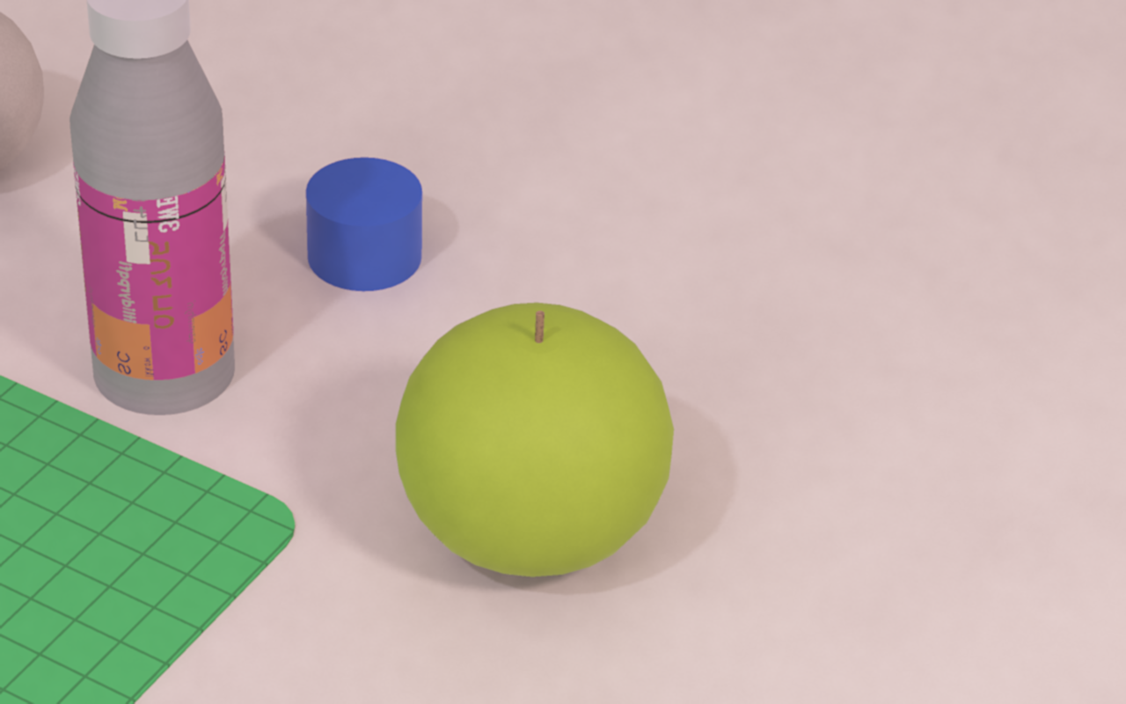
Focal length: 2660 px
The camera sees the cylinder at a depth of 0.9 m.
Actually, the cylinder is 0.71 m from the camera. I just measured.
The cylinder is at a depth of 0.71 m.
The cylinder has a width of 0.03 m.
